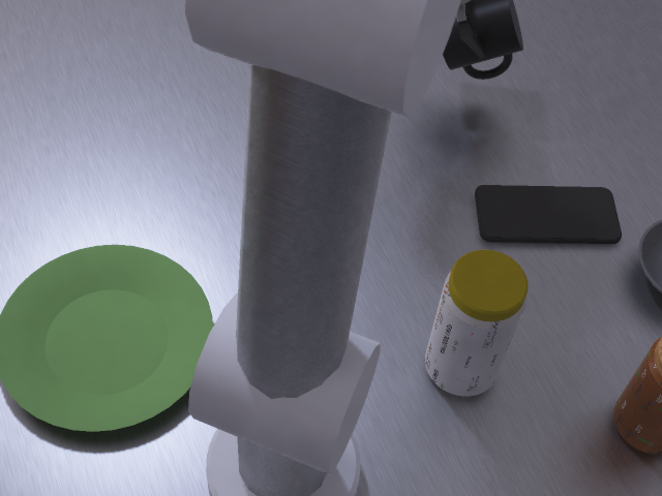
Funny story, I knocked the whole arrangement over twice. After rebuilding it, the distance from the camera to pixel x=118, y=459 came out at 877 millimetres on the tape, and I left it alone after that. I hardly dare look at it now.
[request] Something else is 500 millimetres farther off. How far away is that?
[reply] 1377 millimetres.
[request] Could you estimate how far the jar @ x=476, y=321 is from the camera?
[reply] About 824 millimetres.
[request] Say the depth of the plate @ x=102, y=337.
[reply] About 942 millimetres.
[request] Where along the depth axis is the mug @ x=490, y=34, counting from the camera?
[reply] About 1051 millimetres.
